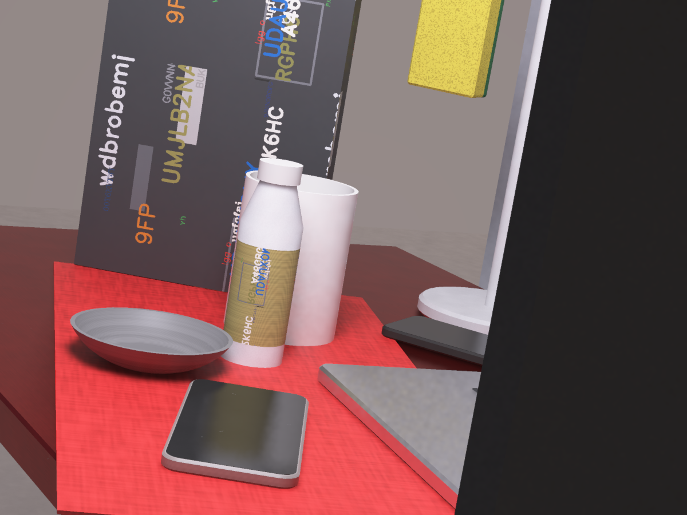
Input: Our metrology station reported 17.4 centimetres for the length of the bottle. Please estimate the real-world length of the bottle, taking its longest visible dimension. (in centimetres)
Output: 17.4cm end to end.
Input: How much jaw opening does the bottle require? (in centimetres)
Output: 5.3cm
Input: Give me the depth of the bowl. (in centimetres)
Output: 130.4cm from the camera.
